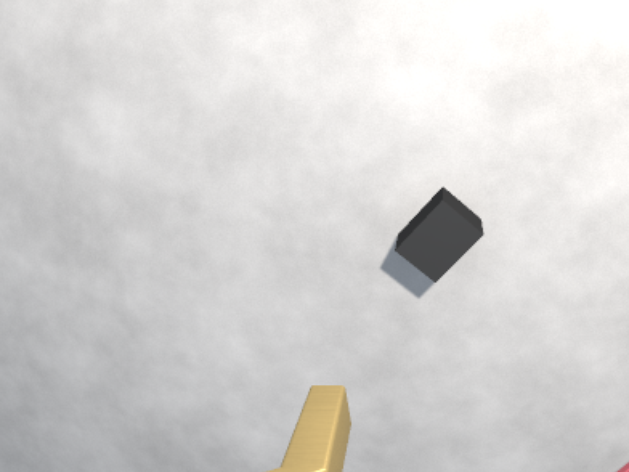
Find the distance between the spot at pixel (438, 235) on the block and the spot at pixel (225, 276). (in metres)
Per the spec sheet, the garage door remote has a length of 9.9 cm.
0.13

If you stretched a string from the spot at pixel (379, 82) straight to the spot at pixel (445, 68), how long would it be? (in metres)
0.033

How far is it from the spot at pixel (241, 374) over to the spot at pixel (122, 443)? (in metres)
0.133

